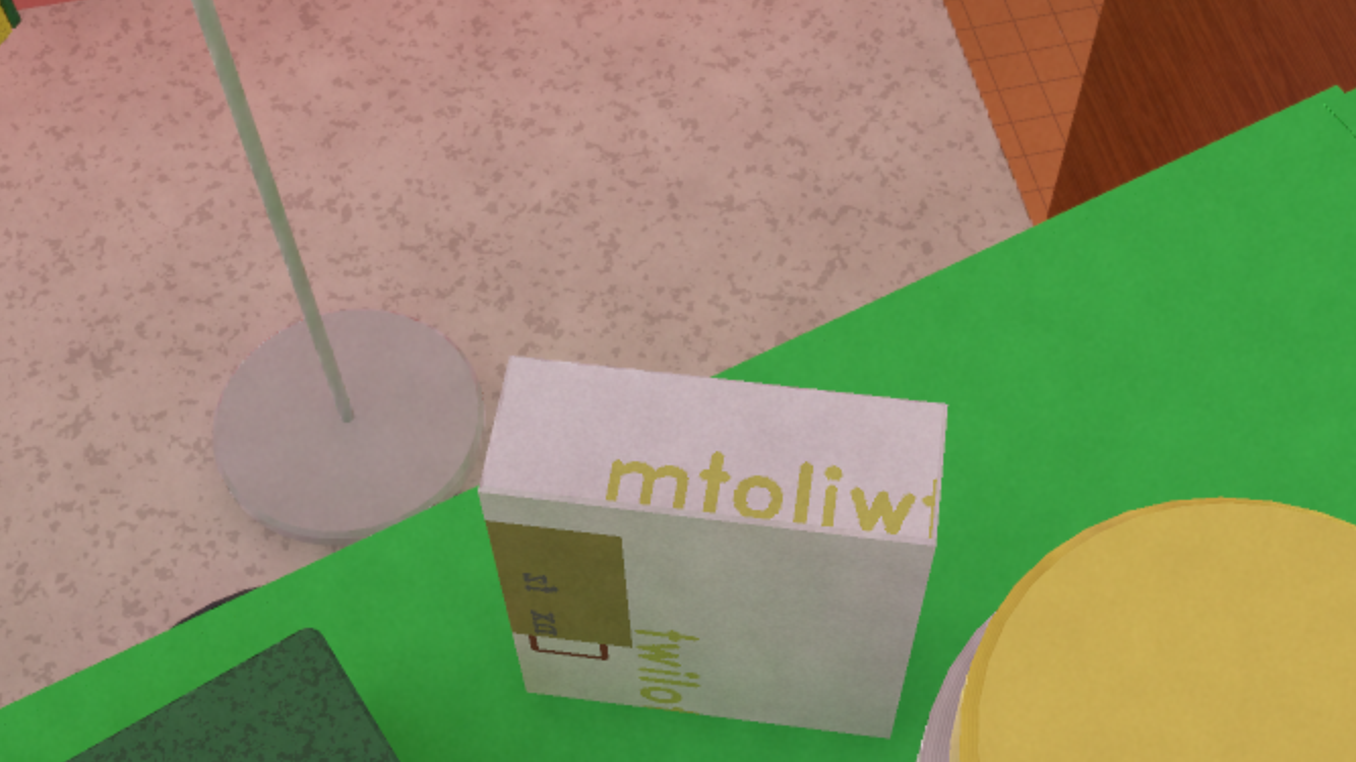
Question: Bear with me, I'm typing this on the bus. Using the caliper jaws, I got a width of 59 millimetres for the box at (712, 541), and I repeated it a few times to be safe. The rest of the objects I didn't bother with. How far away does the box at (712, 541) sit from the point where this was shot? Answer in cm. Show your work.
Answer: Real size ≈ 5.9 cm, as given
Edge pixels: (487, 523), (927, 572)
Apparent size = √((927 − 487)² + (572 − 523)²) = 443 px
Focal length ≈ 1720 px
Depth = focal length × real size ÷ apparent size = 1720 × 5.9 ÷ 443 = 22.9 cm
